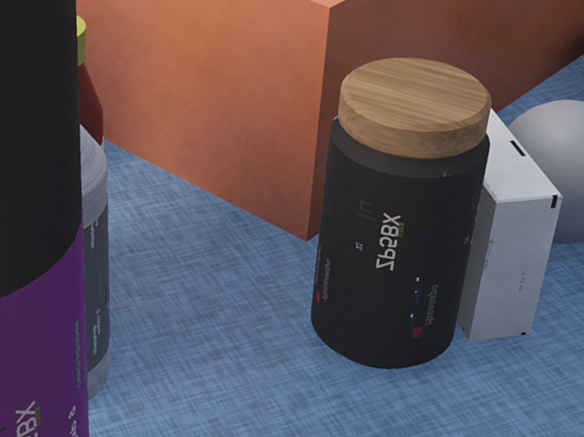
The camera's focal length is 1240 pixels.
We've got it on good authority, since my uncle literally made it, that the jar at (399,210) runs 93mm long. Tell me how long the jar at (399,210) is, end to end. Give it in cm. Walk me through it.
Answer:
Real size ~ 9.3 cm, as given
There's nothing to calculate: the length is 9.3 cm.
